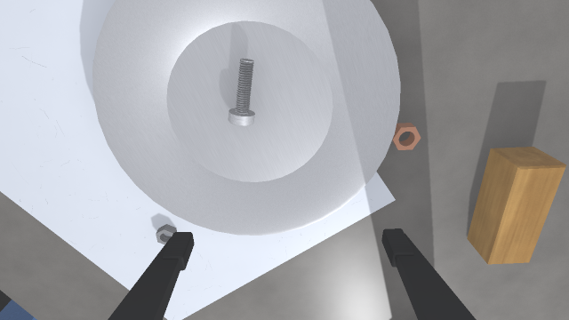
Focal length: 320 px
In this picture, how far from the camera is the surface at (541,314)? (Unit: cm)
~35.8 cm.
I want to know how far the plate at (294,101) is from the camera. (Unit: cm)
~24.2 cm.
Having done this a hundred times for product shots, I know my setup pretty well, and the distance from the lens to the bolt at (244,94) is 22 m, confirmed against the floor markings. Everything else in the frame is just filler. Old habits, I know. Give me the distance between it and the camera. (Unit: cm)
I think there's been a mix-up: it looks like 22.5 cm, not 22 m.
